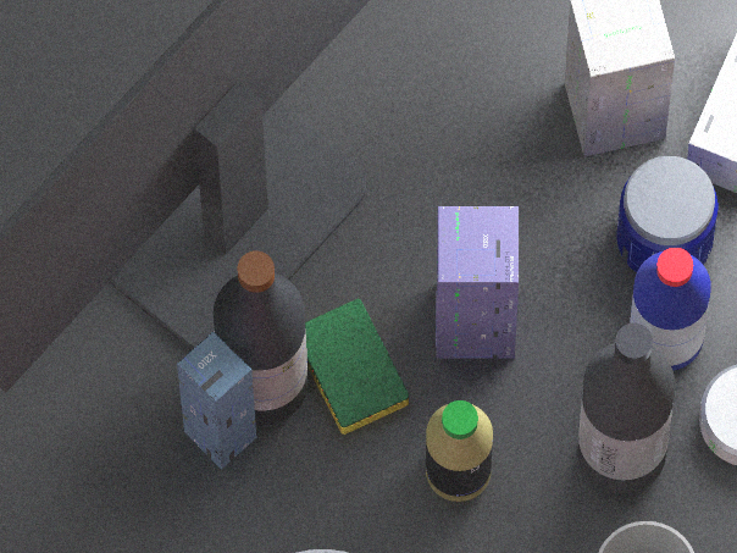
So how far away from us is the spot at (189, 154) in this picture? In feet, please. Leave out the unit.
17.4
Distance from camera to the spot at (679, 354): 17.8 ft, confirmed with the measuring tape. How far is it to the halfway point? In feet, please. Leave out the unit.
8.9
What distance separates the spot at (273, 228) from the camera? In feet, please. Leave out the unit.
18
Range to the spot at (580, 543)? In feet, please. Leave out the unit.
17.8
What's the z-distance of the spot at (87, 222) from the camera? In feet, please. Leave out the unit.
17
